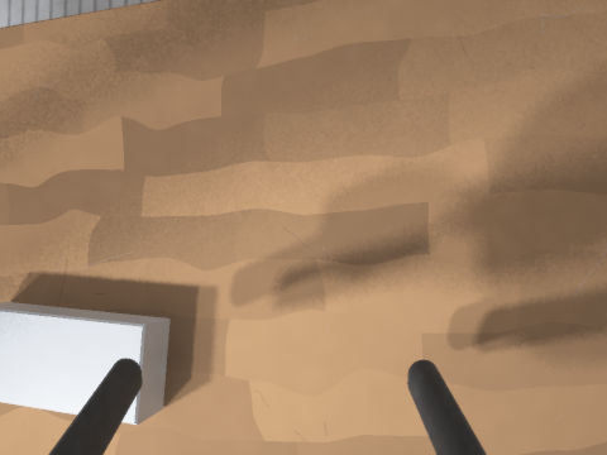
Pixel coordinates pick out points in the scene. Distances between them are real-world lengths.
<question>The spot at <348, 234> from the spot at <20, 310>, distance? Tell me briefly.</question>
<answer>roughly 15.4 cm</answer>
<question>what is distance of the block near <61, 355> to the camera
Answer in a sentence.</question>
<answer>I'd say 19.5 cm.</answer>
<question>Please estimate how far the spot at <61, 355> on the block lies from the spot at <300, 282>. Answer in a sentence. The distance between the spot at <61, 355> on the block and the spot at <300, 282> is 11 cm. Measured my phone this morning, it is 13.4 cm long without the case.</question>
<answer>No need to estimate: it's 11 cm.</answer>
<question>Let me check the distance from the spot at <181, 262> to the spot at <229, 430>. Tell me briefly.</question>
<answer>Straight line: 7.9 cm.</answer>
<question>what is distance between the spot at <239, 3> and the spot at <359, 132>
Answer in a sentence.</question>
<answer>I get 8.8 cm.</answer>
